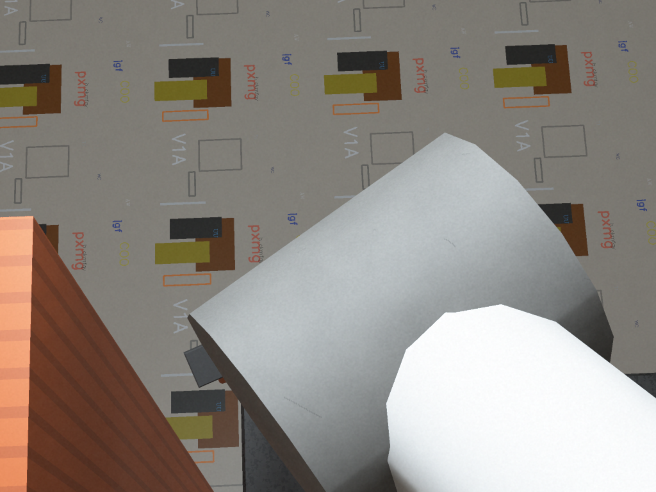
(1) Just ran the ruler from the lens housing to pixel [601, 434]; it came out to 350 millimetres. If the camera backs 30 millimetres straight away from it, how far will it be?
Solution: 380 millimetres
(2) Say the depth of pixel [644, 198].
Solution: 1804 millimetres
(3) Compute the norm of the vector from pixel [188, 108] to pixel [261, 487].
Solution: 1108 millimetres
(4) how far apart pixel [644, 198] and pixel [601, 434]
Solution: 1500 millimetres
